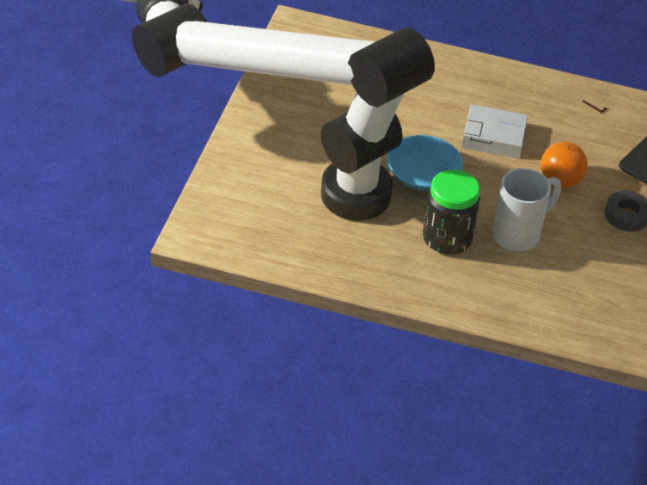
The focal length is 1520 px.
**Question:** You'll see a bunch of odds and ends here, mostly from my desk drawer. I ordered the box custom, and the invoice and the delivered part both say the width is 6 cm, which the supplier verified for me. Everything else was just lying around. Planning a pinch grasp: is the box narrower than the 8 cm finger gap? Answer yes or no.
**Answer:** Yes

